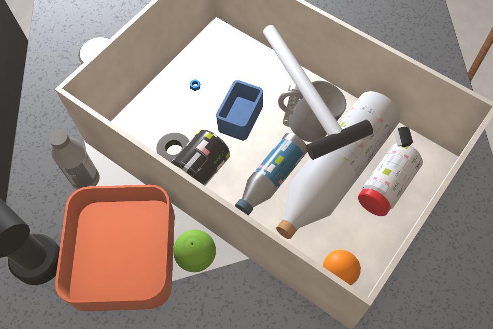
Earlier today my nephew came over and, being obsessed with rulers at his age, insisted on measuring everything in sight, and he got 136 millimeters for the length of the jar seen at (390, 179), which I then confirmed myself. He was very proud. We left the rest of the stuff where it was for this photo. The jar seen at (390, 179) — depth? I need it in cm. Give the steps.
Actual size = 13.6 cm, as given
Opposite edges: (368, 210), (412, 147)
Size in pixels = √((412 − 368)² + (210 − 147)²) = 77 px
Focal length ≈ 540 px
Distance = focal length × actual size ÷ size in pixels = 540 × 13.6 ÷ 77 = 95.4 cm
